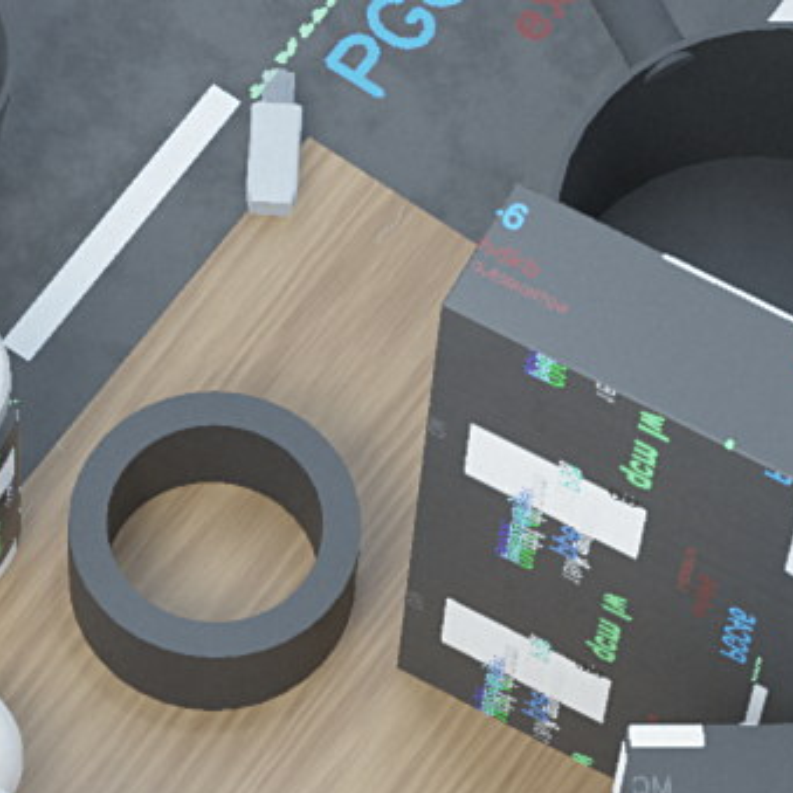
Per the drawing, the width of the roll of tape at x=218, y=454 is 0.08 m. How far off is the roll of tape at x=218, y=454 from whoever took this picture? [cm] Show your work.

Actual span ≈ 8.0 cm (given)
Edge pixels: (69, 550), (359, 550)
Span in pixels = 359 - 69 = 290 px
Focal length ≈ 5850 px
Distance = focal length · actual span / span in pixels = 5850 · 8.0 / 290 = 161.4 cm
